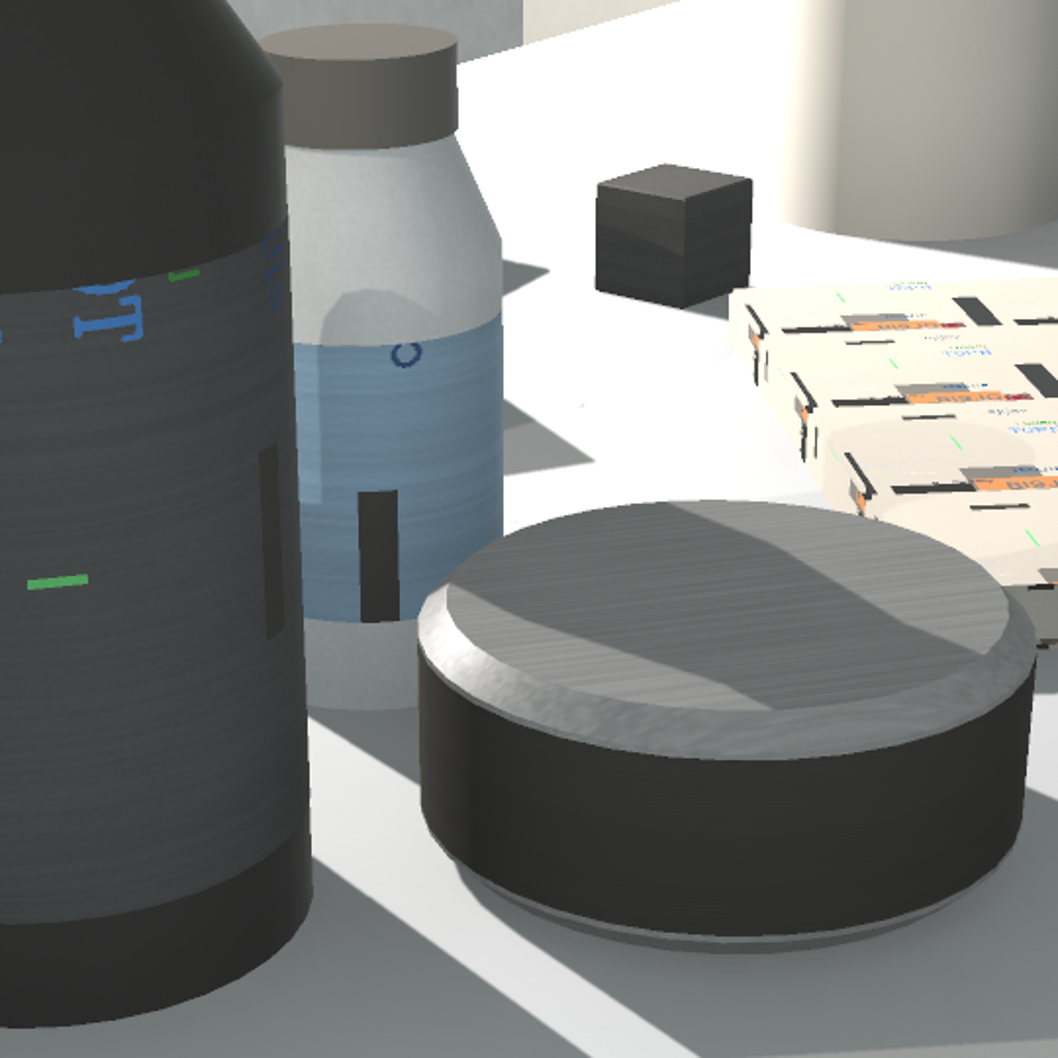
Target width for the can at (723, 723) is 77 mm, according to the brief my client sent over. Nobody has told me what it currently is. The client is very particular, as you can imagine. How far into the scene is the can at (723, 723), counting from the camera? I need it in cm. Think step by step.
Actual span ≈ 8.1 cm
Opposite edges: (420, 726), (1029, 726)
Apparent span = 1029 − 420 = 609 px
Focal length ≈ 2610 px
Distance from the camera = focal length × actual span ÷ apparent span = 2610 × 8.1 ÷ 609 = 34.7 cm
